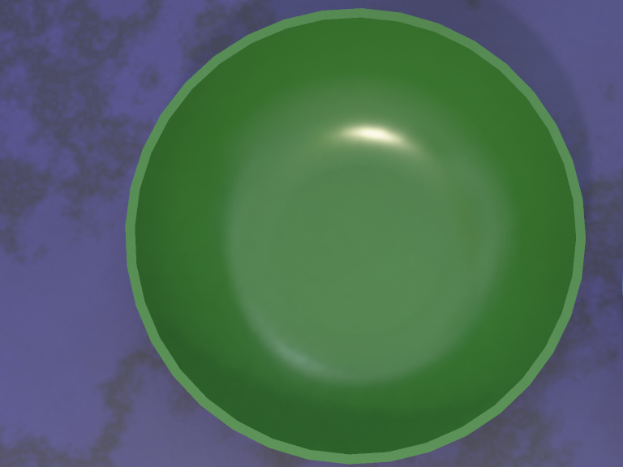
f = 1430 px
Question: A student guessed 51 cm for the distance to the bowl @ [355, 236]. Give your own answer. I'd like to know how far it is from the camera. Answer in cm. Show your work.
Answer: Actual size: about 14.3 cm
Opposite edges: (151, 134), (559, 338)
Size in the image = sqrt((559 - 151)^2 + (338 - 134)^2) = 456 px
Depth = focal length * actual size / size in the image = 1430 * 14.3 / 456 = 44.8 cm
